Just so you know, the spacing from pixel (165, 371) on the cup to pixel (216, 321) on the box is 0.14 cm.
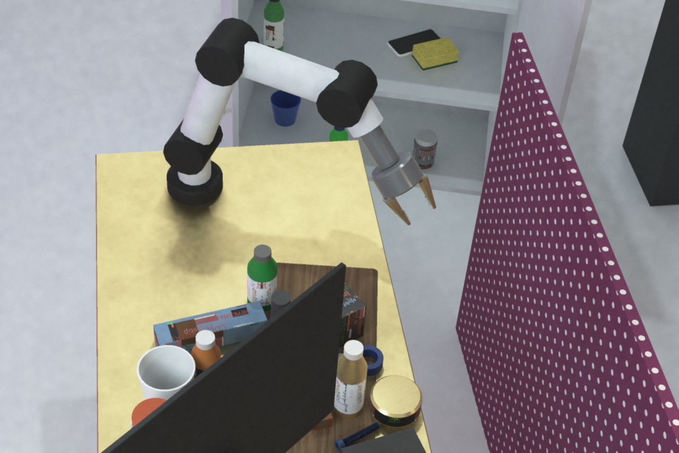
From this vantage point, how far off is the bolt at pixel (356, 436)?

About 1.91 meters

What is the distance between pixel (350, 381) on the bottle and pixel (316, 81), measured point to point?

About 0.51 meters

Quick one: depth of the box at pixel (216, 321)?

About 2.03 meters

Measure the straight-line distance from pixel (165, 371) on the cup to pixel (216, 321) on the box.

Roughly 0.14 meters. The 0.14 cm figure must have the wrong number or unit.

